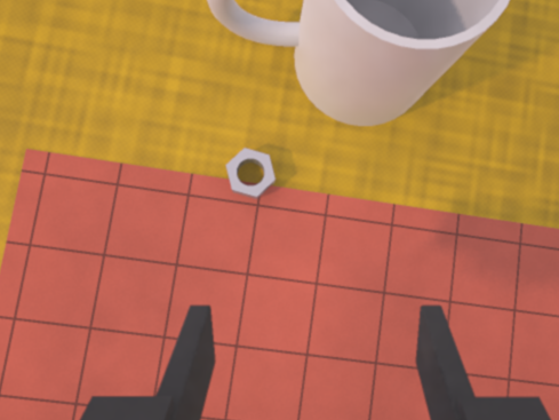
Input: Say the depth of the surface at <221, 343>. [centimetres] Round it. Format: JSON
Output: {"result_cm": 24}
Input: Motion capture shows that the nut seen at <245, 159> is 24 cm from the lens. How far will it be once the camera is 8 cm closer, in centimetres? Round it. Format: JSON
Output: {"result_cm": 16}
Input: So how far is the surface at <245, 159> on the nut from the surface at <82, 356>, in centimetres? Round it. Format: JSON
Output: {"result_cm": 11}
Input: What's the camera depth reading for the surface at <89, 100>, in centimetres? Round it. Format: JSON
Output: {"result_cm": 25}
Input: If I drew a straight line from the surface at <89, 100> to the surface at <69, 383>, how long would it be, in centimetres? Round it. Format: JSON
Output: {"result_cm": 12}
